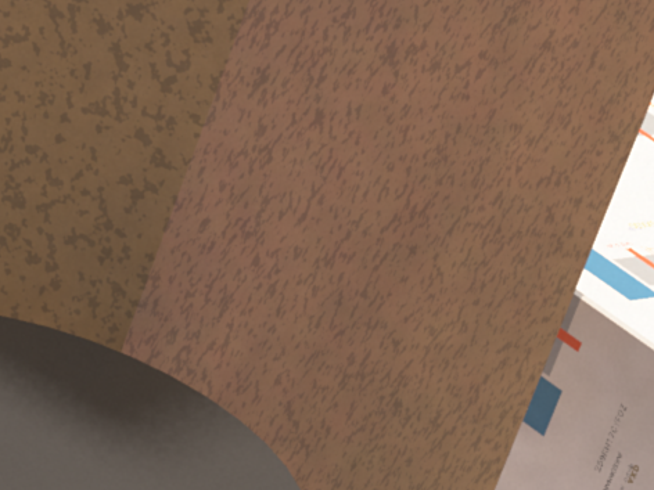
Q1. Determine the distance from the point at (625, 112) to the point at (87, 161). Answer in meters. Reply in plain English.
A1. The Euclidean distance from the point at (625, 112) to the point at (87, 161) measures 0.19 meters.

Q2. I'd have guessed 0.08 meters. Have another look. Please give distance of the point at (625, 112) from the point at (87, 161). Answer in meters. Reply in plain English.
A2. The segment joining the point at (625, 112) and the point at (87, 161) has a length of 0.19 meters.

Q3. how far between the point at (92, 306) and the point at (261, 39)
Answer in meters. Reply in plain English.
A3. Taking depth into account, the point at (92, 306) and the point at (261, 39) are 0.047 meters apart.

